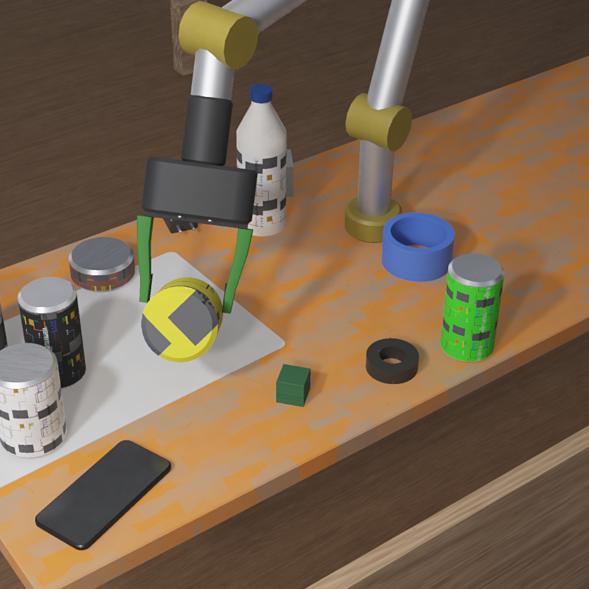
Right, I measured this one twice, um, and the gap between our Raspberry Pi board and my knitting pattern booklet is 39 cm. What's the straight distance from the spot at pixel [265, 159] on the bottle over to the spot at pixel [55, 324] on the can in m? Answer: 0.4 m
